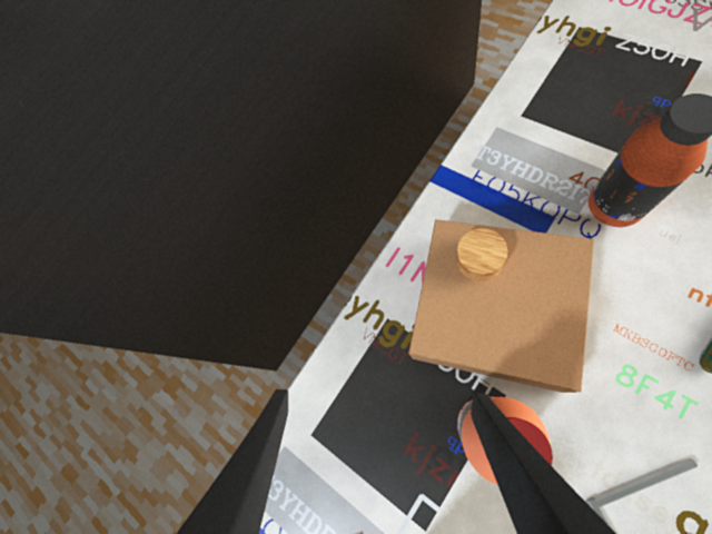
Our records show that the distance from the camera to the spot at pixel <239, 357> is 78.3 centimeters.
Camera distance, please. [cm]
78.3cm.
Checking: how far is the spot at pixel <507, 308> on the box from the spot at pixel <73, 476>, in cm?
123cm.
